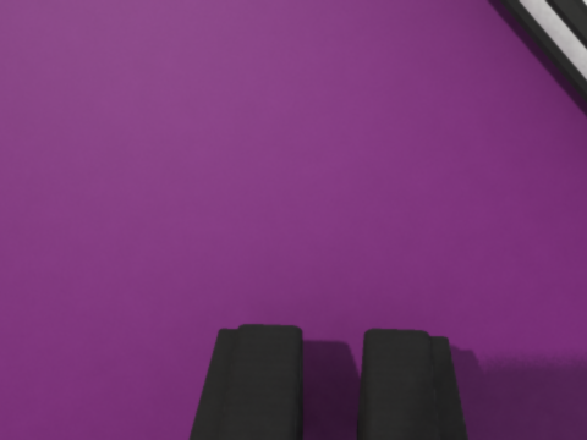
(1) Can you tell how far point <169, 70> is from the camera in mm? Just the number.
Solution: 105
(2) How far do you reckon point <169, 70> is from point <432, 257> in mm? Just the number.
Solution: 47
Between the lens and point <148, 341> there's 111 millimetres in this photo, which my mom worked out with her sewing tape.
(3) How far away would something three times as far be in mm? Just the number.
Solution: 333
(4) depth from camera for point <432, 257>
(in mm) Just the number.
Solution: 106
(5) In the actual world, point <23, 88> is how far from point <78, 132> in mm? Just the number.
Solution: 11
